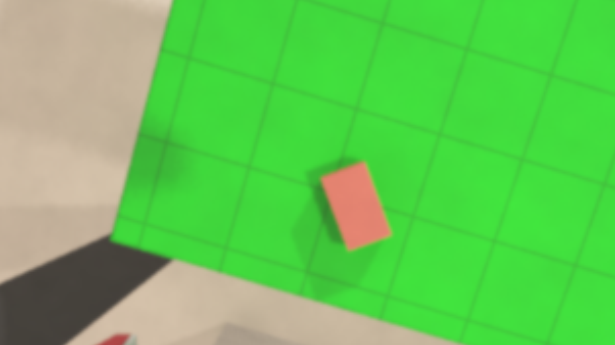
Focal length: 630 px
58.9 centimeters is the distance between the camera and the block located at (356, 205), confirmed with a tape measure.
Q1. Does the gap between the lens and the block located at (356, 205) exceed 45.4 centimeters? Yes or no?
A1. Yes

